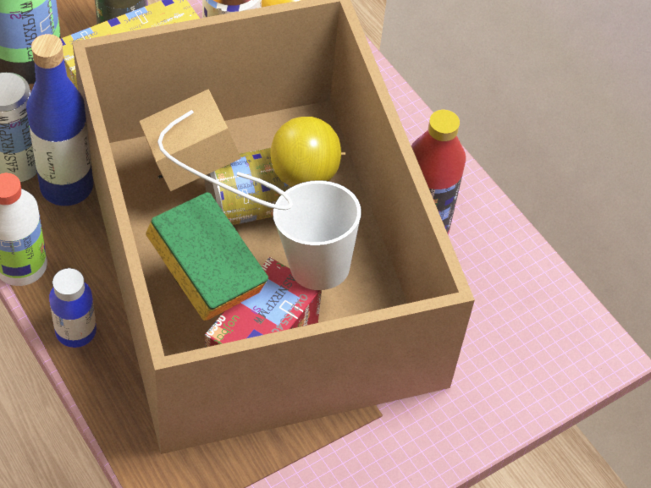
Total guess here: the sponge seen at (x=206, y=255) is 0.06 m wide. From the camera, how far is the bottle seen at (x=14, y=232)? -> Its depth is about 1.43 m.
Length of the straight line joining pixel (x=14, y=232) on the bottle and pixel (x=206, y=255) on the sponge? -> Around 0.2 m, point to point.
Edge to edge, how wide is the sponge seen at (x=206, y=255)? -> 0.08 m
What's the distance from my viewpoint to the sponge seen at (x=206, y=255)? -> 1.39 m, roughly.
